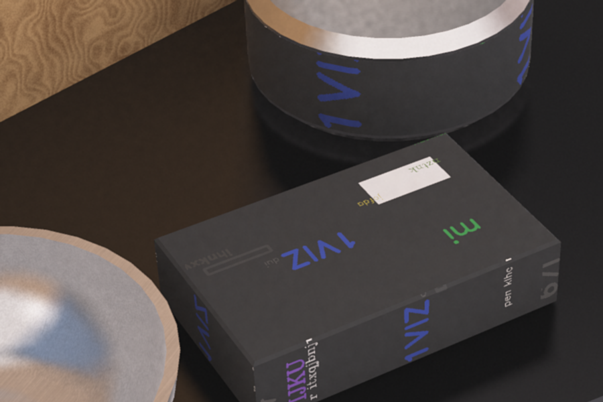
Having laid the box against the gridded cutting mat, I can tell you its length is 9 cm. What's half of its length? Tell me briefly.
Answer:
That would be 4.5 cm.
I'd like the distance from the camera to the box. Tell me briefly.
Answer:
That's 42.3 cm.
